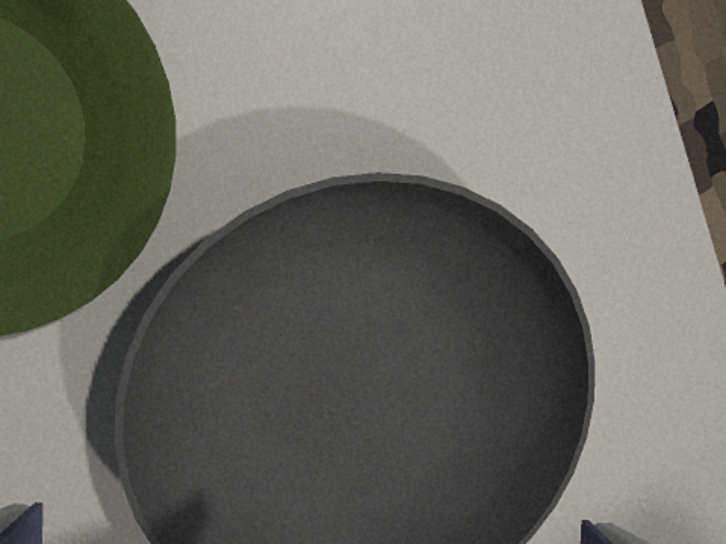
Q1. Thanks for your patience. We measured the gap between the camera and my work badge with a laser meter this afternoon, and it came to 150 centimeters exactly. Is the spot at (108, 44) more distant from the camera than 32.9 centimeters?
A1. no

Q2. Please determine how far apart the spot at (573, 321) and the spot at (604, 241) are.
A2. 5.9 centimeters

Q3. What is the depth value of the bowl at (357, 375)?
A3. 33.1 centimeters

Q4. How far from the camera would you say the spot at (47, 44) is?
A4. 26.6 centimeters

